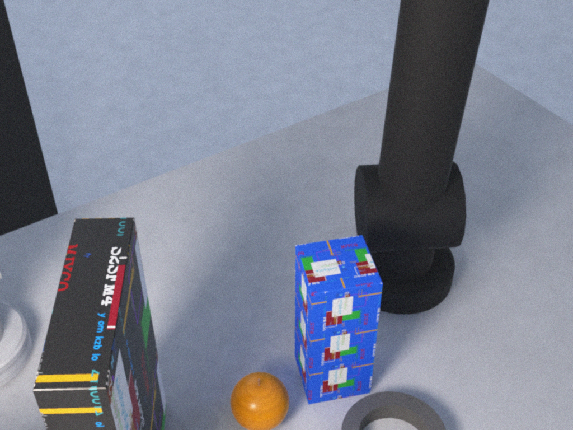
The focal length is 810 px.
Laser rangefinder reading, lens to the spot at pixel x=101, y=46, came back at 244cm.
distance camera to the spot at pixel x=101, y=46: 244cm
